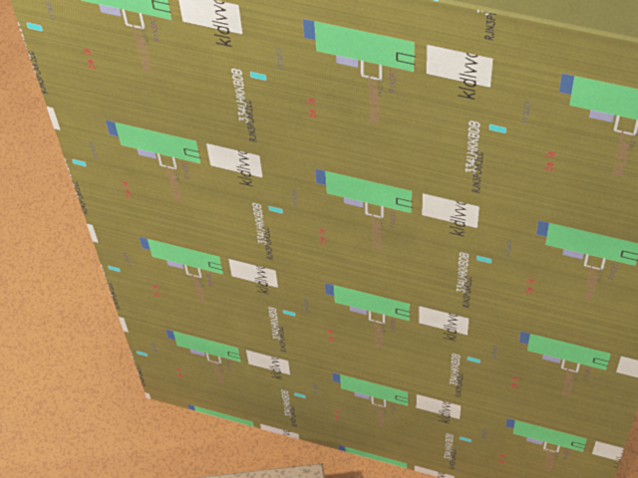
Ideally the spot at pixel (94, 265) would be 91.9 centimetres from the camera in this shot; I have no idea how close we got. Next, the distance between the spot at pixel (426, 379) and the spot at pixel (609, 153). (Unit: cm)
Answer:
Looks like 16.9 centimetres.
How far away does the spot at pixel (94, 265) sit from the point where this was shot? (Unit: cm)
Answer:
I'd say 66.1 centimetres.
